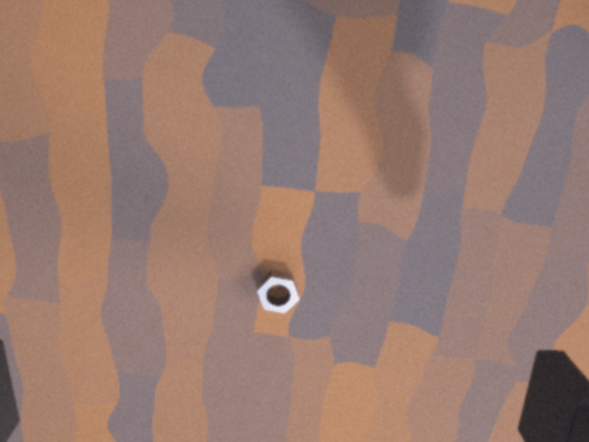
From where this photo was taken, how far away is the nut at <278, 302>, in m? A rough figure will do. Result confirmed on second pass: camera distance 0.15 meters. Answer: 0.15 meters
